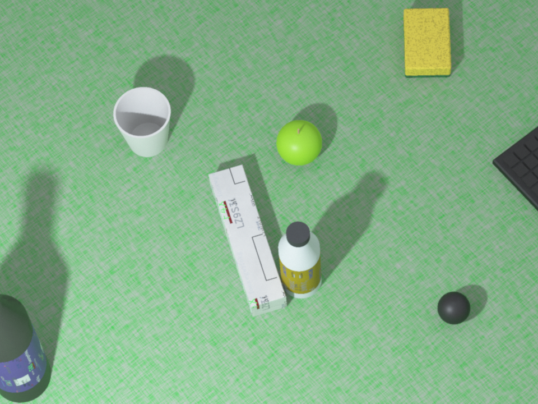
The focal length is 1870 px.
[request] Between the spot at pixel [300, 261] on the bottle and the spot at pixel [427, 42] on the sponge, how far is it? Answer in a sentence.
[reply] I'd say 0.41 m.
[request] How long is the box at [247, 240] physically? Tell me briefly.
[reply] Around 0.21 m, longest side.
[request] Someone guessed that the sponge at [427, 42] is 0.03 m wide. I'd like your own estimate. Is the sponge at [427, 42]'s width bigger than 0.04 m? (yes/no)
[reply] yes
